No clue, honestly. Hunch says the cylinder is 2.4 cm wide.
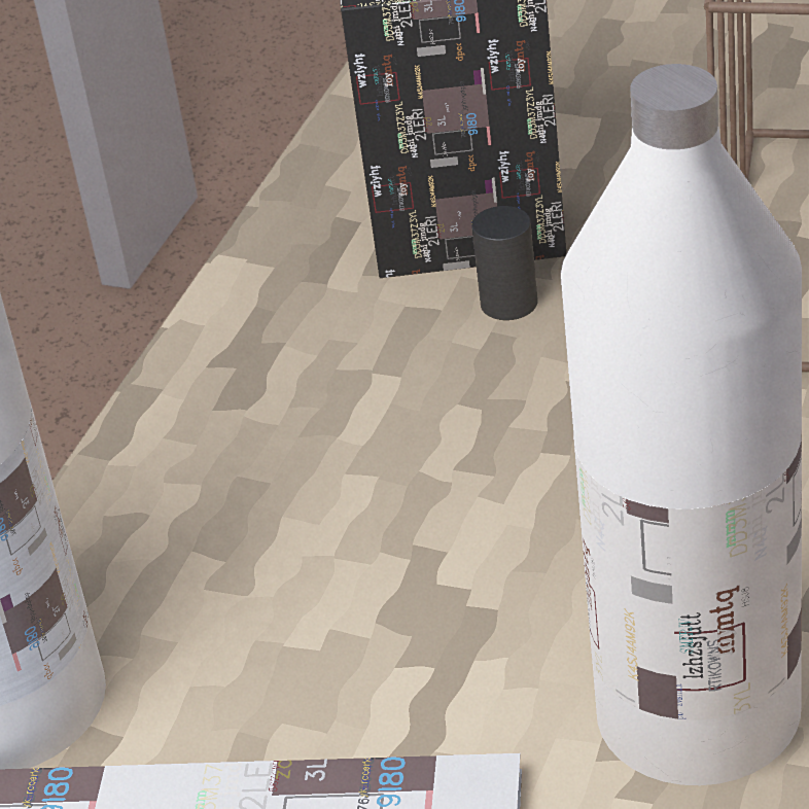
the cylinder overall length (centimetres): 5.9
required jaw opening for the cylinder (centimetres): 2.9
